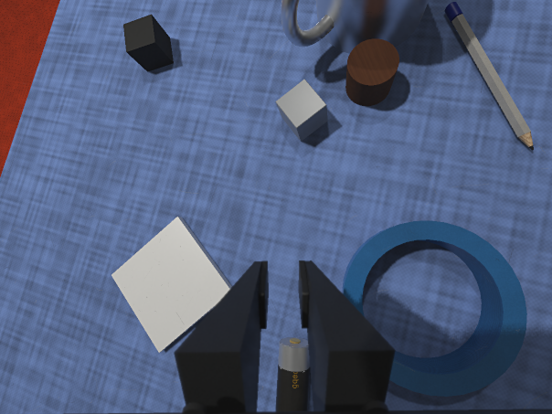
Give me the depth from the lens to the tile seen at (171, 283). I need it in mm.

about 215 millimeters

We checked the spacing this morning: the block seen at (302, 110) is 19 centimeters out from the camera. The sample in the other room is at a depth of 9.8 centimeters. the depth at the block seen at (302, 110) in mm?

190 millimeters

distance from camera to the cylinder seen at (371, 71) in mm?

about 181 millimeters

